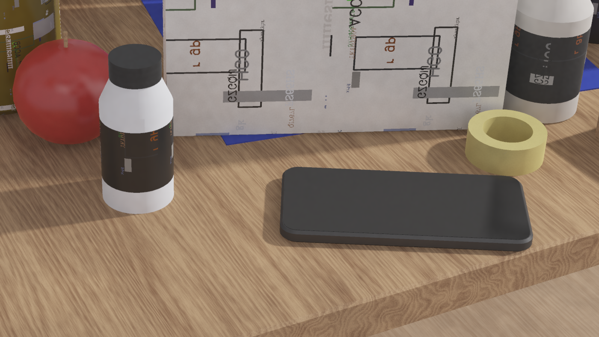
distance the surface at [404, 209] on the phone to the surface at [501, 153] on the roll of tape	8.3 cm
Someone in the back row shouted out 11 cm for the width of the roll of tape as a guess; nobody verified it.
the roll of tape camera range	85.5 cm
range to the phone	81.2 cm
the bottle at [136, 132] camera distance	78.1 cm
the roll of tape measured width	4.9 cm
